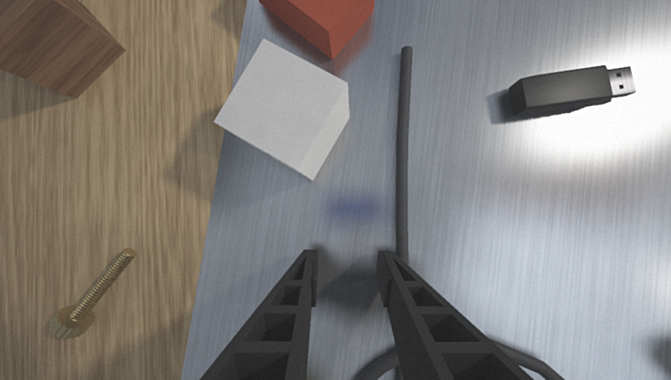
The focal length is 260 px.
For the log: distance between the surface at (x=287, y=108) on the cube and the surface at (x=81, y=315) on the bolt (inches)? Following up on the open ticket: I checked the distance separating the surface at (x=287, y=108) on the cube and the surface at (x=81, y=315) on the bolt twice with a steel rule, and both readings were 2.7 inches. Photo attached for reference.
2.7 inches
